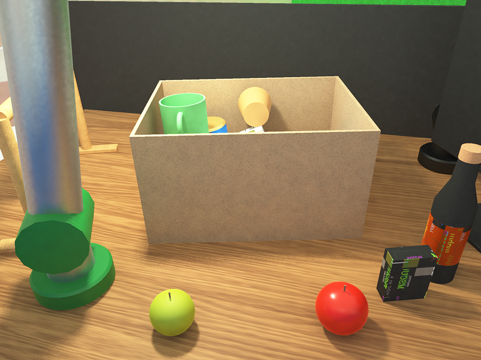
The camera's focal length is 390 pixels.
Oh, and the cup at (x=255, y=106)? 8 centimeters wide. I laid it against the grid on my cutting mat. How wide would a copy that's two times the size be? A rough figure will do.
That would be 16 centimeters.
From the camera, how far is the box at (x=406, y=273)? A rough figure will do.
The camera is 66 centimeters from the box at (x=406, y=273).
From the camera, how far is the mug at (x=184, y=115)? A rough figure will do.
The depth is 83 centimeters.
